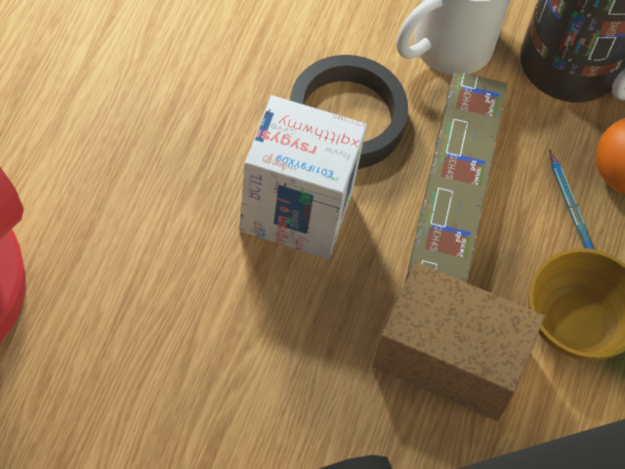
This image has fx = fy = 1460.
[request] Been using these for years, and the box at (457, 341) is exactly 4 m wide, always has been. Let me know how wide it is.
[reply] 4 m can't be right. It looks like about 4 inches.
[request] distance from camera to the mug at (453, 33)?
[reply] 47.2 inches
